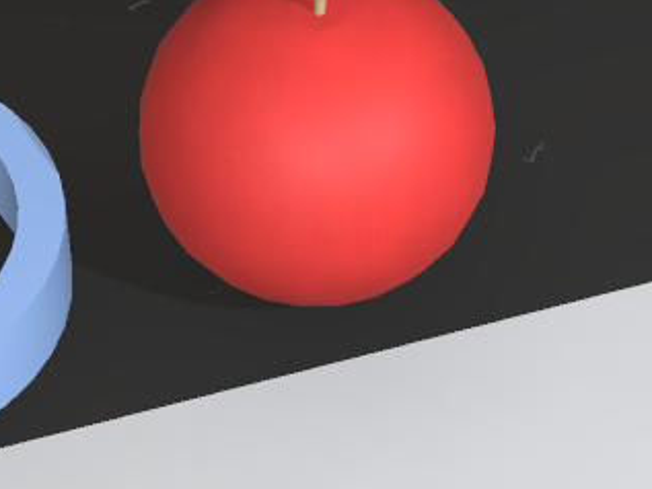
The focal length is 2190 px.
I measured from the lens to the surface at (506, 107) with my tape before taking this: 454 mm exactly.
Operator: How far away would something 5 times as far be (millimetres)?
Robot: 2270
